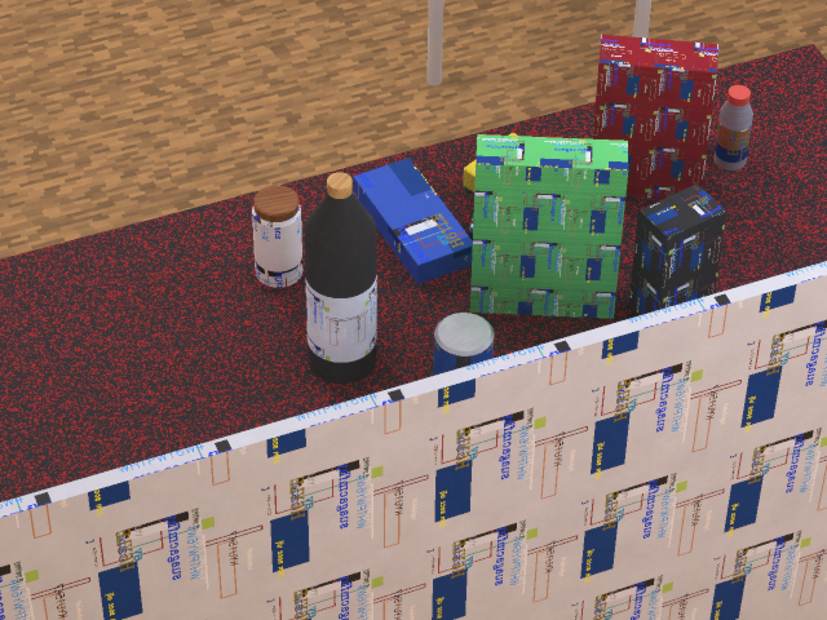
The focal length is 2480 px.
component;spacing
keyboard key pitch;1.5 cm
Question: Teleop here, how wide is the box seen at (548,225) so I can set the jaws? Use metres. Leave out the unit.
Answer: 0.19

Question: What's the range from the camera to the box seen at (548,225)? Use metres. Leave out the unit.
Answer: 3.12

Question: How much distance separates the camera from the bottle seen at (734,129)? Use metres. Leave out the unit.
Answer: 3.39

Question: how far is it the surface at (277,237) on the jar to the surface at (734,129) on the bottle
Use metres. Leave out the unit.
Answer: 0.66

